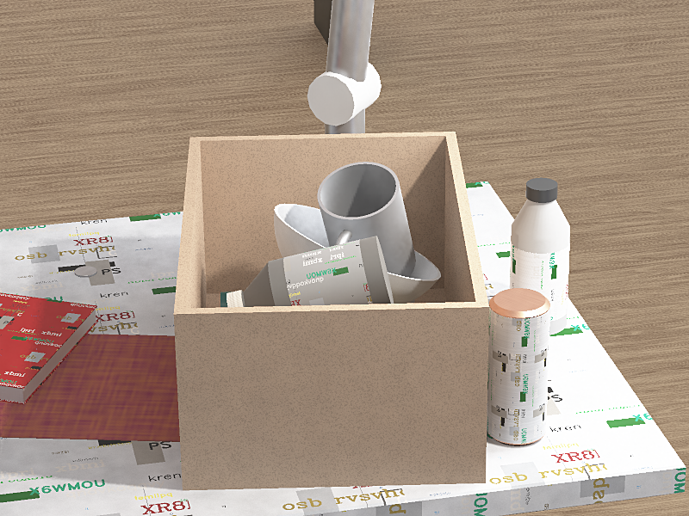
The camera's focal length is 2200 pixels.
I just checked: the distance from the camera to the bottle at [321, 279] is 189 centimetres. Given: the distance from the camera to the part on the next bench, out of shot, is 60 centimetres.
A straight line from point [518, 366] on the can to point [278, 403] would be 22 centimetres long.
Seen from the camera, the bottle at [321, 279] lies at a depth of 189 centimetres.
